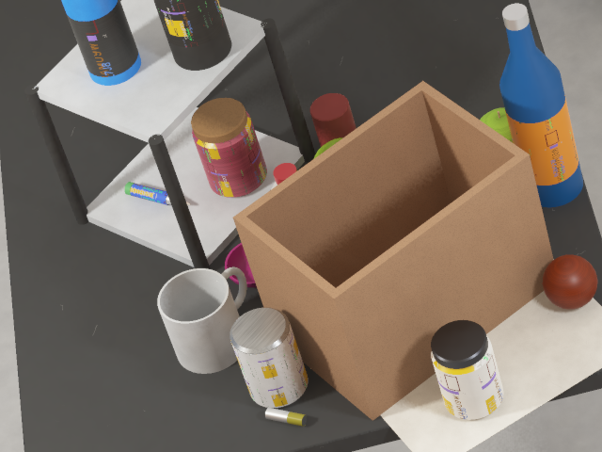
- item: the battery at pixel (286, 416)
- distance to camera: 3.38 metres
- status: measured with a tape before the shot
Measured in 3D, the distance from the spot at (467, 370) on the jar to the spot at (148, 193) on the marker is 0.63 metres.
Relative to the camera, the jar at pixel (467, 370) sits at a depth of 3.26 metres.
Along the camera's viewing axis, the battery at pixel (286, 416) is 3.38 metres out.
